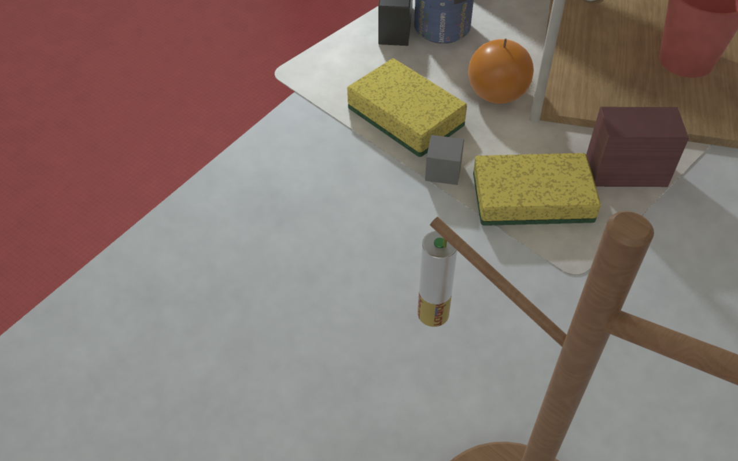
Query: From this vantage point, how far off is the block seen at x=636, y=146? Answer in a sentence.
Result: I'd estimate 718 millimeters.
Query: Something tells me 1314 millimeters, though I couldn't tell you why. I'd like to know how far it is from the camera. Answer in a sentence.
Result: It's 718 millimeters away.
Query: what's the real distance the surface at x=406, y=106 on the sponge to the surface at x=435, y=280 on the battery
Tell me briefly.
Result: Straight line: 433 millimeters.
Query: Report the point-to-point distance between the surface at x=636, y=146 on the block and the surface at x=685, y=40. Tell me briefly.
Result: Roughly 182 millimeters in a straight line.
